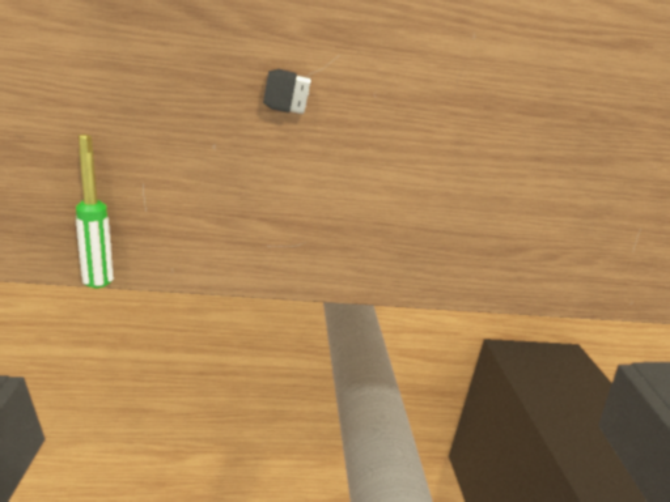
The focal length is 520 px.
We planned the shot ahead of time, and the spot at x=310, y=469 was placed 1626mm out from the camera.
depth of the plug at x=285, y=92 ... 323mm
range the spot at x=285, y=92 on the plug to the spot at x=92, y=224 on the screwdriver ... 152mm
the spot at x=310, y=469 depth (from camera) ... 1626mm
